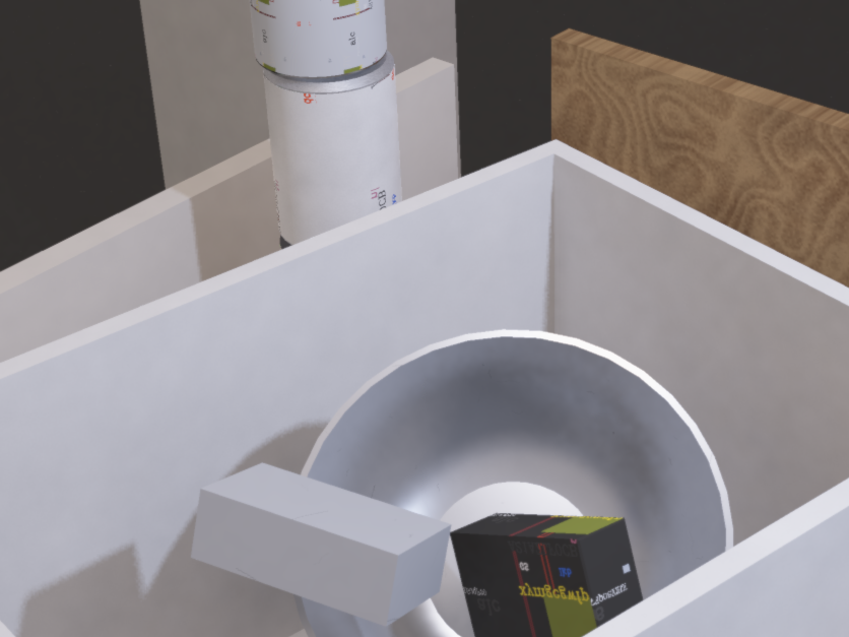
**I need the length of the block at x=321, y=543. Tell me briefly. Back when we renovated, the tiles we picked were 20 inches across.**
4.1 inches end to end.

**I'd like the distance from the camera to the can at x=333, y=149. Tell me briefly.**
Around 40 inches.

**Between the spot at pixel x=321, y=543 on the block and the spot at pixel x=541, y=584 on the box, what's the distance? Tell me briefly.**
Around 3.6 inches, point to point.

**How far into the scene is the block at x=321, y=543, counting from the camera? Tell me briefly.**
Somewhere near 28.2 inches.

